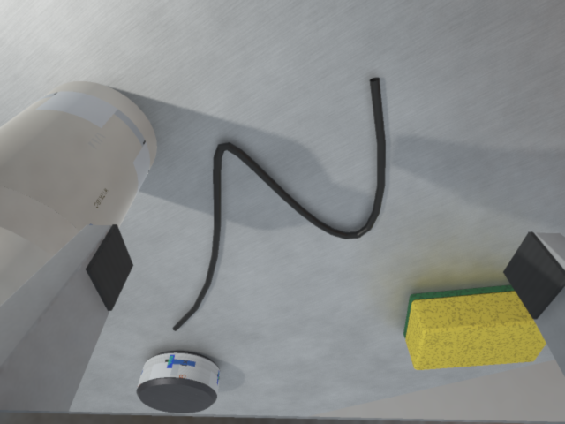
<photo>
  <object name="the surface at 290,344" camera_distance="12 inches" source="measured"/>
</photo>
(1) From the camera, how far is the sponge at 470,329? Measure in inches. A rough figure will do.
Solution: The depth is 9 inches.
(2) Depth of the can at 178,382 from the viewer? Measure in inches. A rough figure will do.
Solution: The camera is 11 inches from the can at 178,382.
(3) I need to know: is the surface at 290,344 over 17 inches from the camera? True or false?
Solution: false
